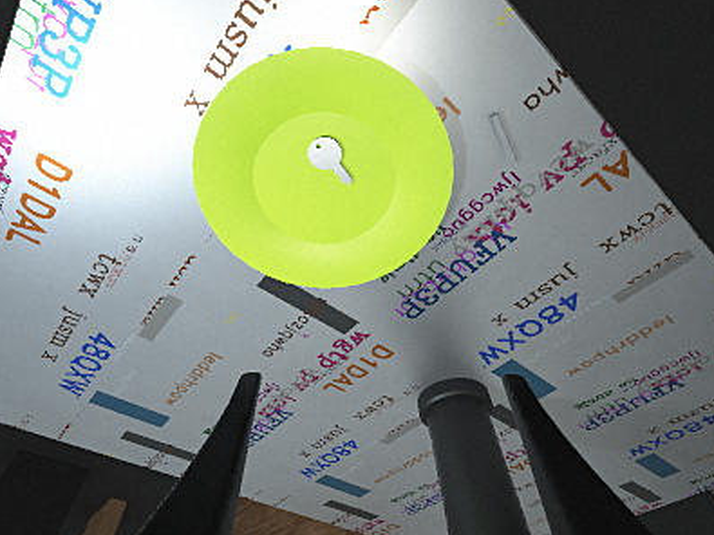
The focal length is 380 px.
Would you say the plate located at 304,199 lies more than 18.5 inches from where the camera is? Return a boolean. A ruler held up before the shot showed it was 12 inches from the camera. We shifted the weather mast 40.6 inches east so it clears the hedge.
False
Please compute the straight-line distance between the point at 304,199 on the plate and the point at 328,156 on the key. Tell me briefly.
Straight line: 1.7 inches.
